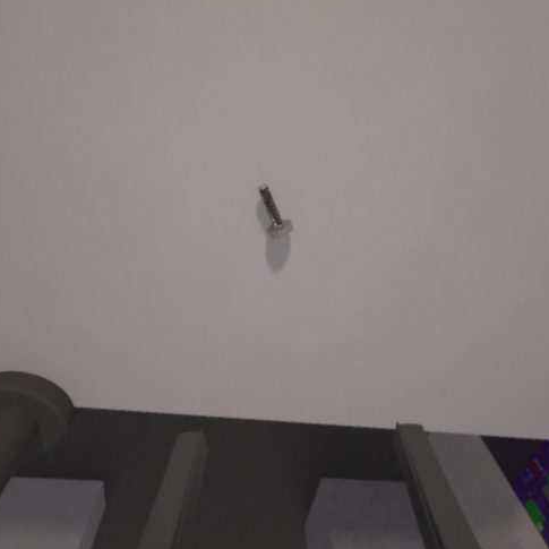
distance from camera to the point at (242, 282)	0.304 m.
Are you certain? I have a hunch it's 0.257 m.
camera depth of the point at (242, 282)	0.304 m.
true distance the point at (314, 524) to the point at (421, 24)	2.347 m.
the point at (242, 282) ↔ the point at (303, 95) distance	0.146 m.
